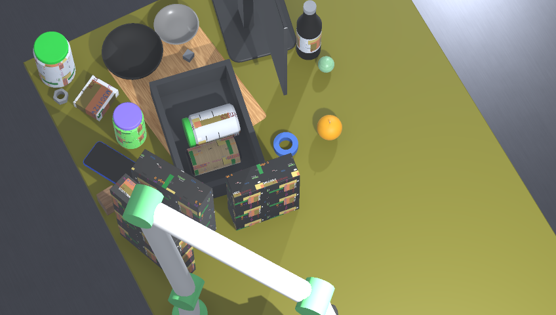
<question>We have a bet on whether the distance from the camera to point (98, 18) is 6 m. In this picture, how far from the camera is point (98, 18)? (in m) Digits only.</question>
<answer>5.31</answer>
